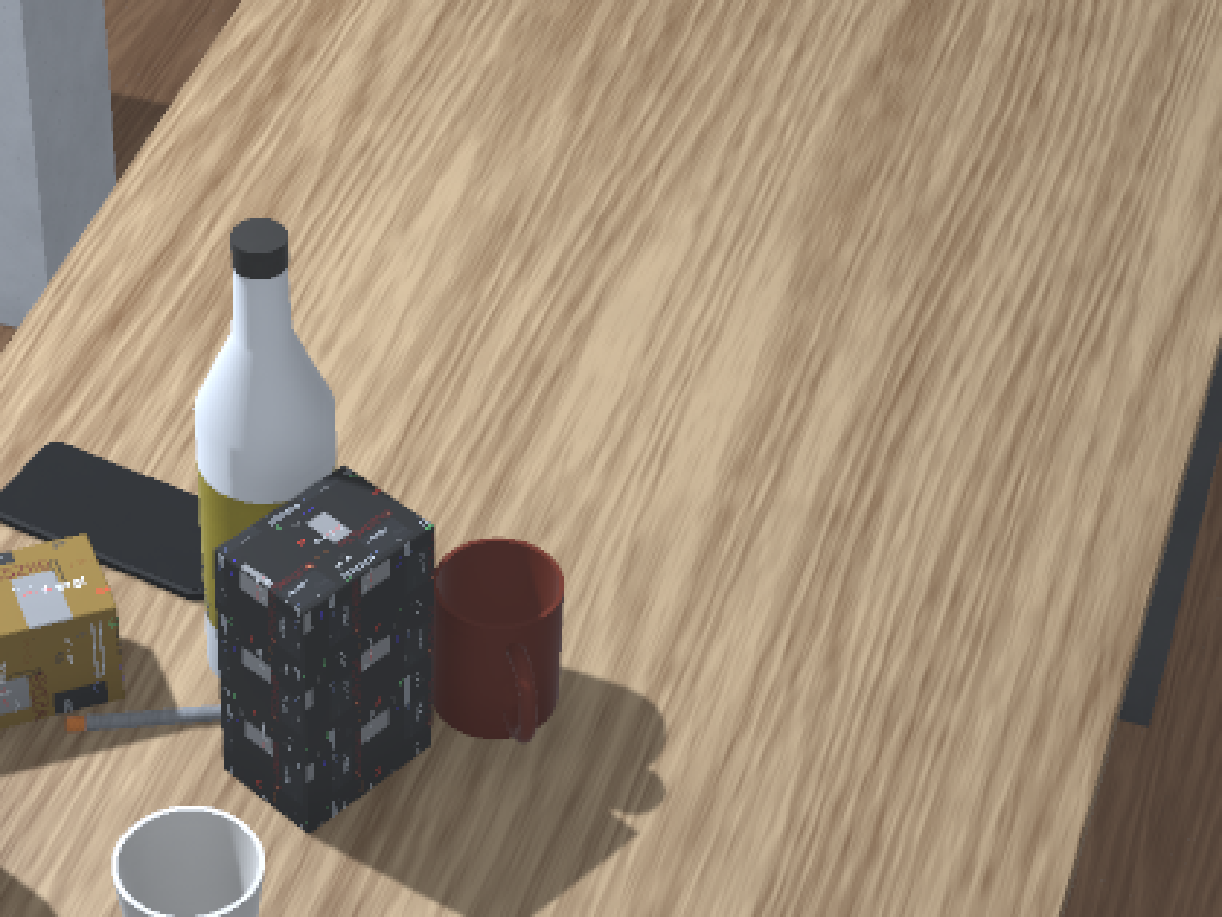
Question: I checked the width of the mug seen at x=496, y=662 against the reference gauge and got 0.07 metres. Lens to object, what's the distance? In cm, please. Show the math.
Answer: Actual span = 7.0 cm (as stated)
Edges: (436, 638), (561, 641)
Span in the image = sqrt((561 - 436)**2 + (641 - 638)**2) = 125 px
Focal length ~ 3210 px
Distance = focal length * actual span / span in the image = 3210 * 7.0 / 125 = 179.8 cm
